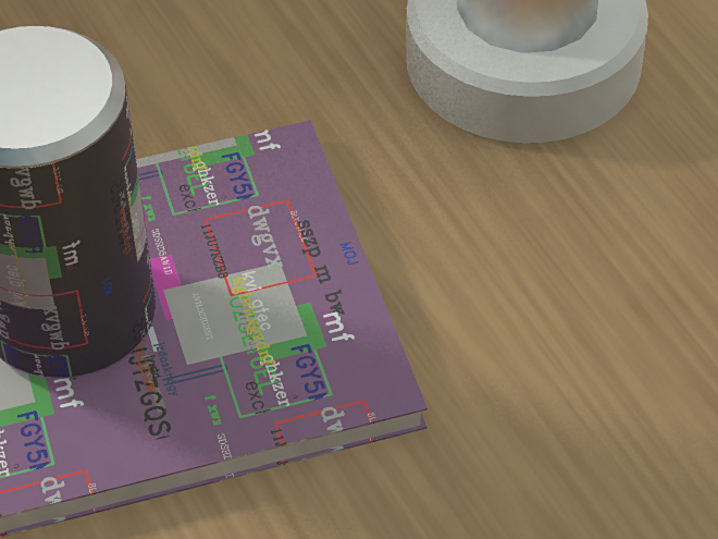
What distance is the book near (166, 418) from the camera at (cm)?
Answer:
72.1 cm
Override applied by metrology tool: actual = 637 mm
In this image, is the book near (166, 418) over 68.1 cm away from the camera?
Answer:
no
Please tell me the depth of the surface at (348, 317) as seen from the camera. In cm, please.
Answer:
66.3 cm
